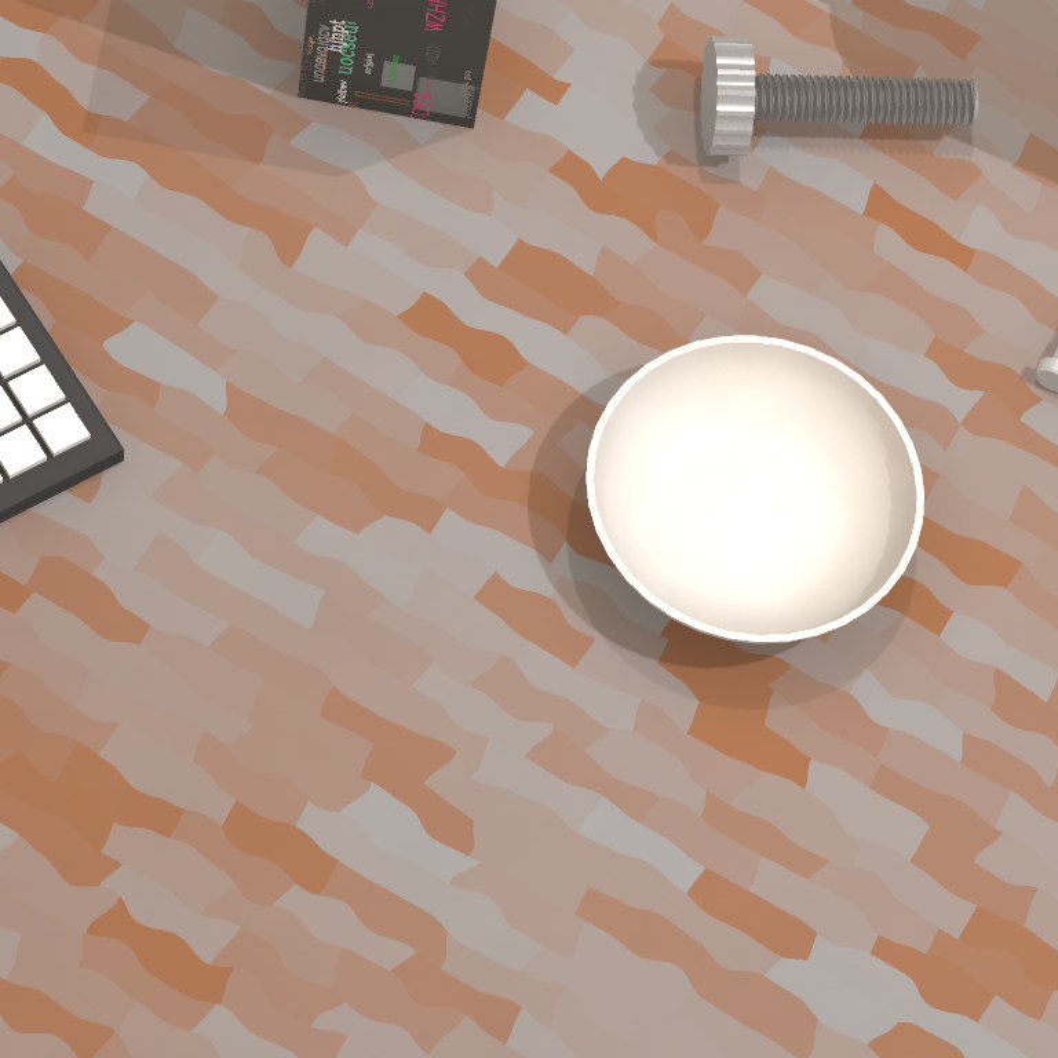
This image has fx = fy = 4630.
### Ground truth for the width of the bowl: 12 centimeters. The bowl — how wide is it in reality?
12 centimeters

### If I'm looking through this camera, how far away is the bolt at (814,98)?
171 centimeters

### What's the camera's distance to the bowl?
166 centimeters

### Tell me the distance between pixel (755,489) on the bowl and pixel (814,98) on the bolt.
15 centimeters

